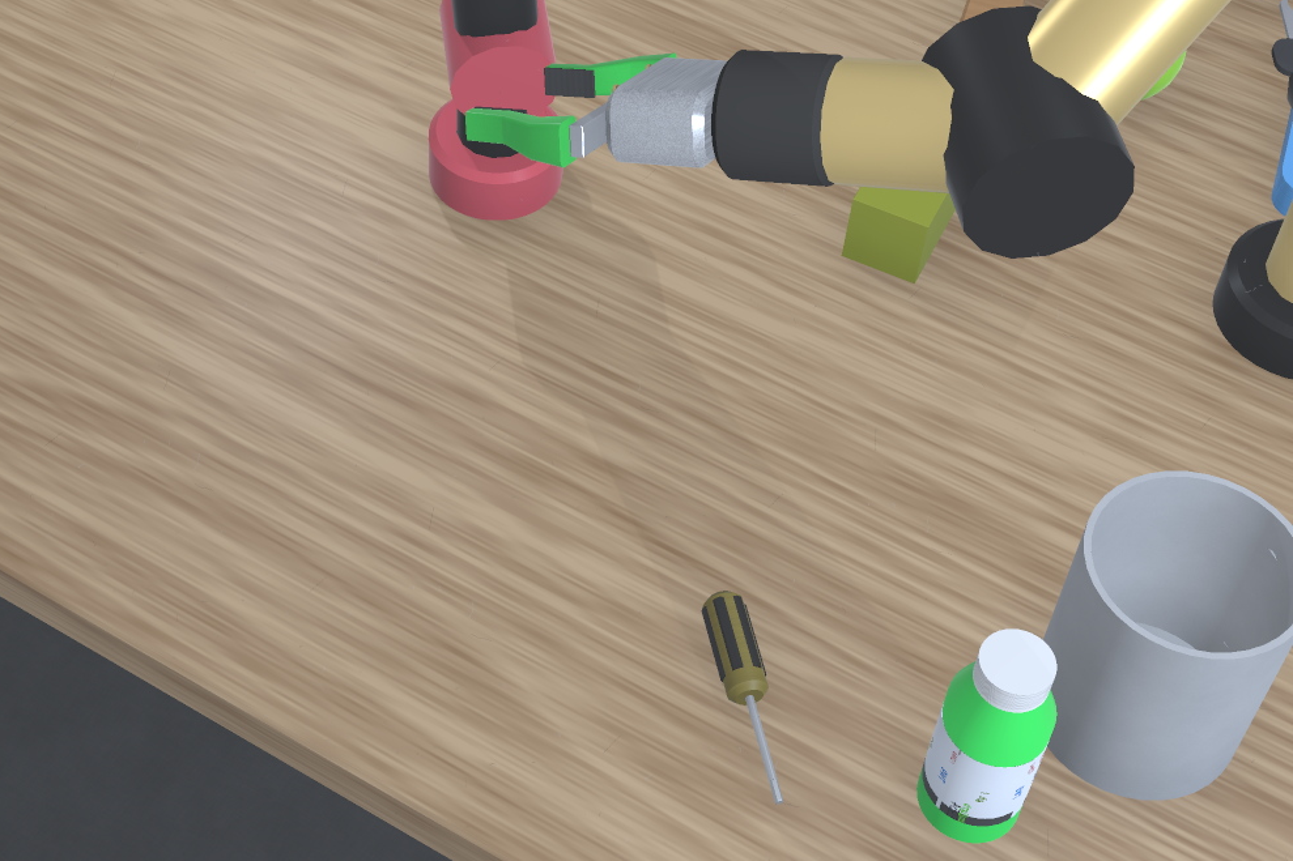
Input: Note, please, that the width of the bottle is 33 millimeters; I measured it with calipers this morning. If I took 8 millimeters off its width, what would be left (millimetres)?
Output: 25 millimeters
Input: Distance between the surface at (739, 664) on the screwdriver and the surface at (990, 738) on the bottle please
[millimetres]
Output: approximately 100 millimeters
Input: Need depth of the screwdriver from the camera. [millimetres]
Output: approximately 770 millimeters
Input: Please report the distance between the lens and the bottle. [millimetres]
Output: approximately 698 millimeters
